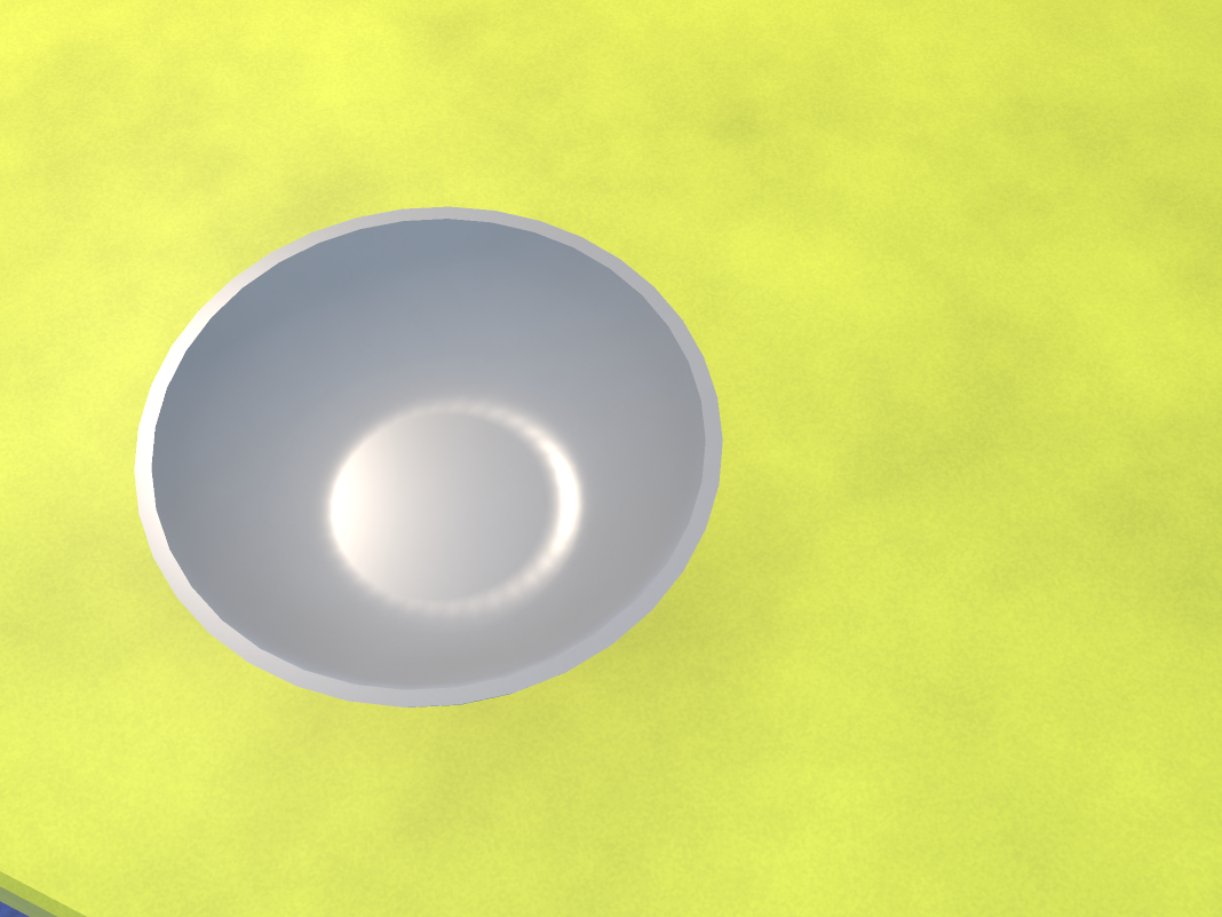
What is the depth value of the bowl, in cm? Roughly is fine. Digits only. 30
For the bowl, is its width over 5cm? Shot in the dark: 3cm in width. yep
